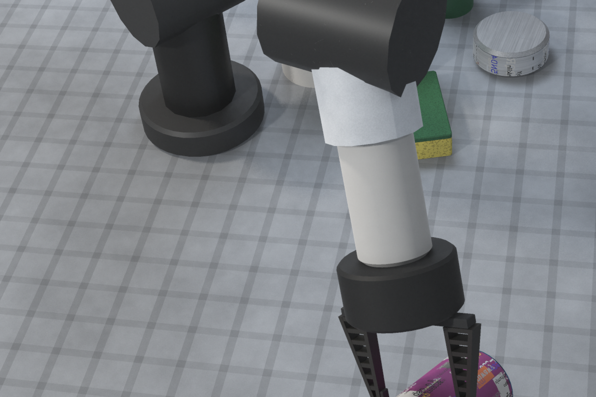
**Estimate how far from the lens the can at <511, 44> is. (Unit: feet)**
4.5ft

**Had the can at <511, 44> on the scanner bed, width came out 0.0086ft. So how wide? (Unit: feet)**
About 0.3ft, going by the photo. Is 0.0086ft a typo?

